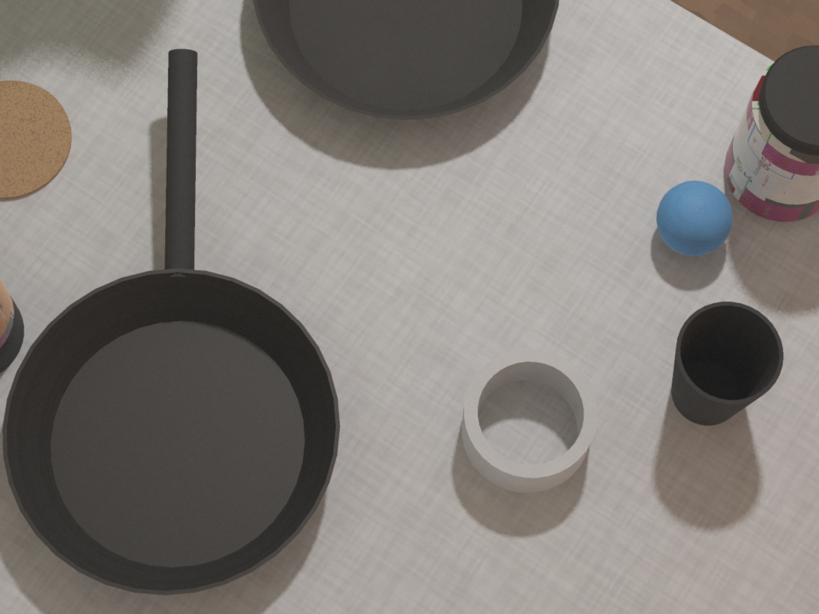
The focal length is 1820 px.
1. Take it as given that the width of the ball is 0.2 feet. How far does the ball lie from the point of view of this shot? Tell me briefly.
Depth: 4.8 feet.
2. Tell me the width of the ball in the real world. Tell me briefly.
0.2 feet
